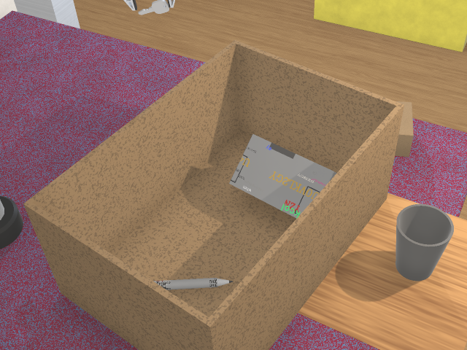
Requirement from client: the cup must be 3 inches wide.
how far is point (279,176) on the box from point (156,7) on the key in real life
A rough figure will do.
13 inches.
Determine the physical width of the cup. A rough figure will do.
2 inches.
